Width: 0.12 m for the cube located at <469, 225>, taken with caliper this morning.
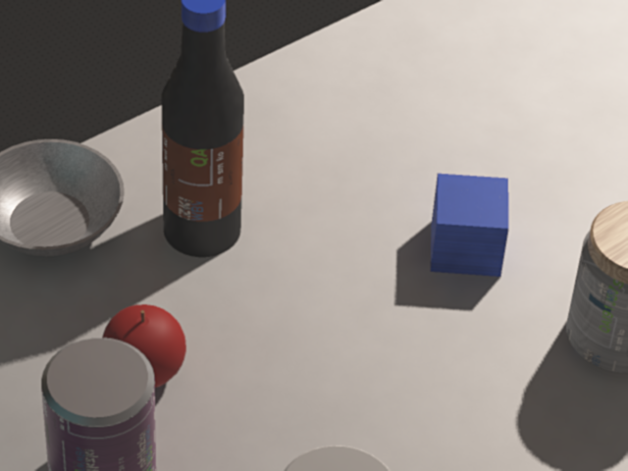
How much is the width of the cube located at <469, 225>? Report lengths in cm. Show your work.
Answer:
Actual span = 12.0 cm, as given
So the width is 12.0 cm.
